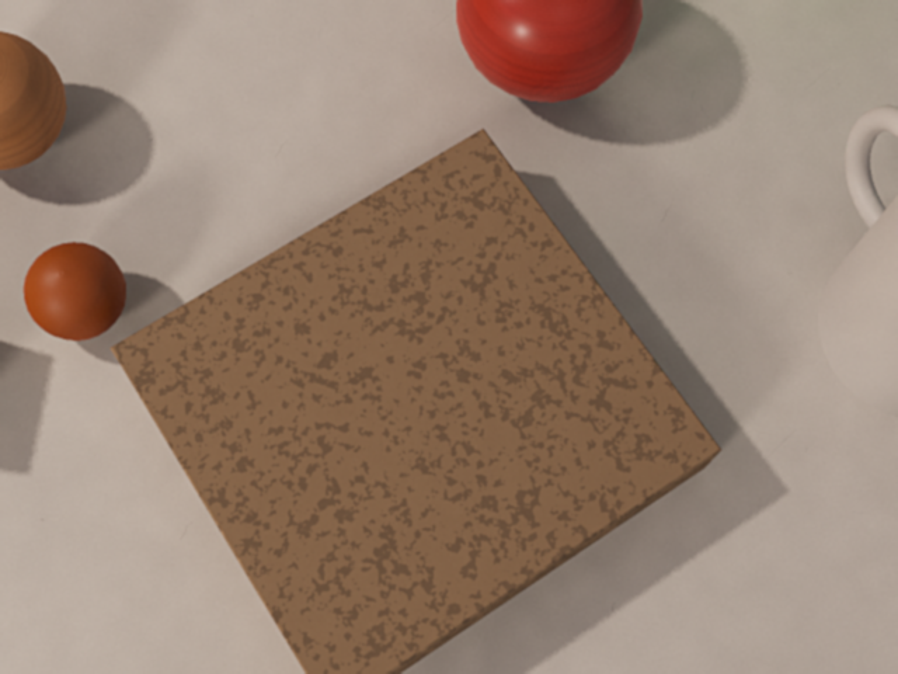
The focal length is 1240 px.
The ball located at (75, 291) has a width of 0.038 m.
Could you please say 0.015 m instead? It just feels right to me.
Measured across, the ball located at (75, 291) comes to 0.038 m.
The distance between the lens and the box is 0.469 m.
